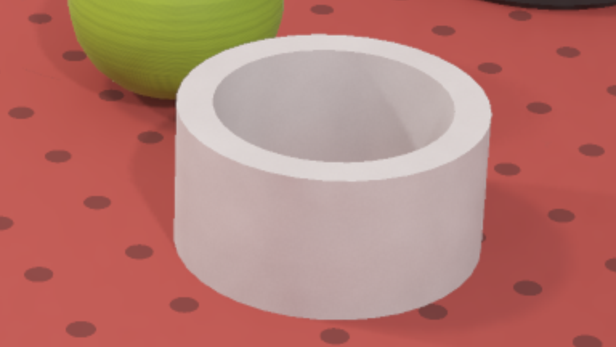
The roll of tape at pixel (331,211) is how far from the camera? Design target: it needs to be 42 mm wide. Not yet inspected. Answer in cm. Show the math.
Physical size ~ 9.6 cm
Endpoints: (175, 177), (485, 177)
Size in the image = 485 - 175 = 310 px
Focal length ~ 2510 px
Depth = focal length * physical size / size in the image = 2510 * 9.6 / 310 = 77.7 cm
